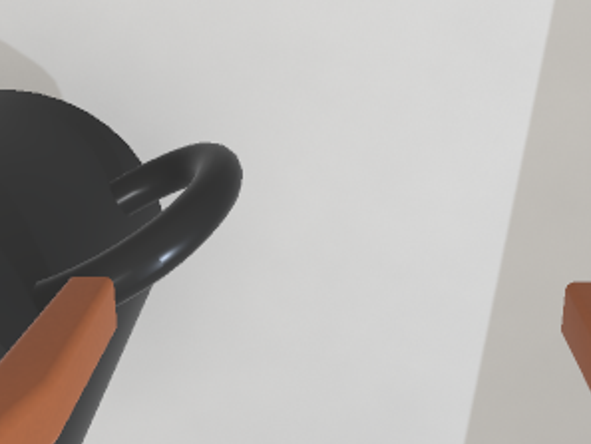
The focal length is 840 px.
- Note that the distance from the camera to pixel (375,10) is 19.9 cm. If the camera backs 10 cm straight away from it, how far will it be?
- 29.9 cm
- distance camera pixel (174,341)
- 23.6 cm
